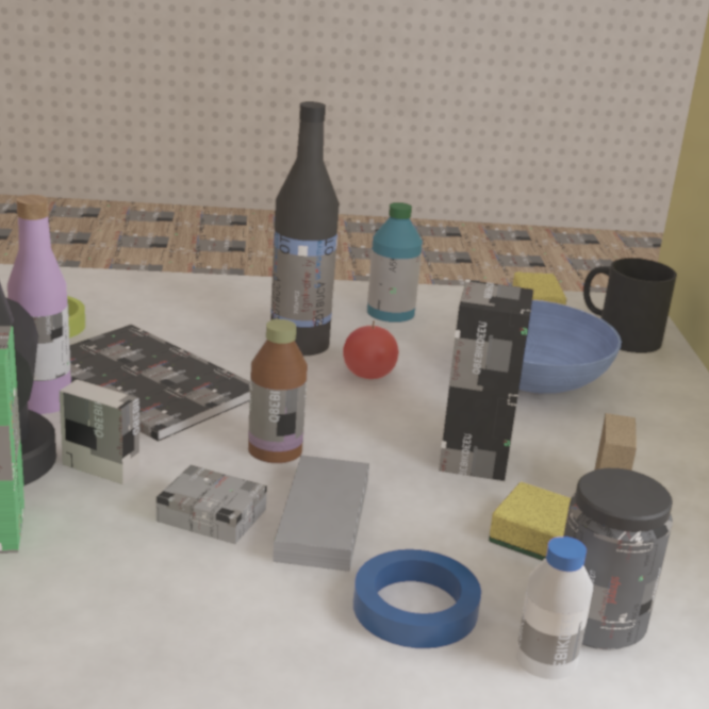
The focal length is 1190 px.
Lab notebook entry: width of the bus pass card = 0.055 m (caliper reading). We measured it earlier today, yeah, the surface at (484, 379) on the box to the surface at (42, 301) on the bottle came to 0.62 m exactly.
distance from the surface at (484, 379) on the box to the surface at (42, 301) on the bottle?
0.62 m
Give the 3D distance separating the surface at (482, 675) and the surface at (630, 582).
0.192 m
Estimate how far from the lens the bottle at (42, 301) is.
1.671 m
